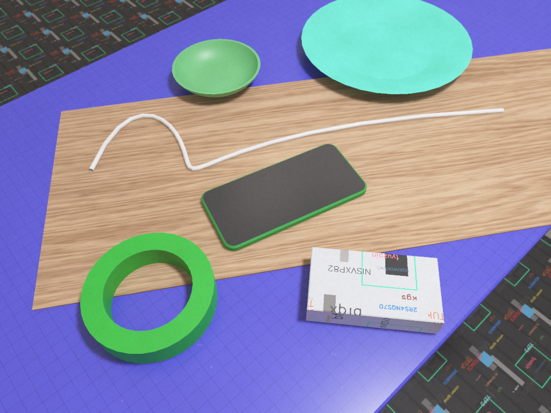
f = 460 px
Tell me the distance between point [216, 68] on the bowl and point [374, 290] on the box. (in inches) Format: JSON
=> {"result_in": 14.4}
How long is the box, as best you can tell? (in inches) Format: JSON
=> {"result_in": 4.3}
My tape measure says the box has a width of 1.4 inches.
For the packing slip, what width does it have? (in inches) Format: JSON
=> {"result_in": 1.4}
